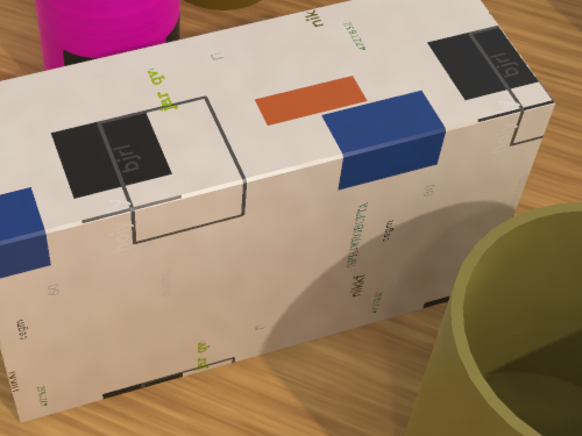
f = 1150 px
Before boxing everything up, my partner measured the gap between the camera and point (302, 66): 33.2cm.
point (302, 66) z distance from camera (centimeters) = 33.2
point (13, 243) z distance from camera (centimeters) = 28.7
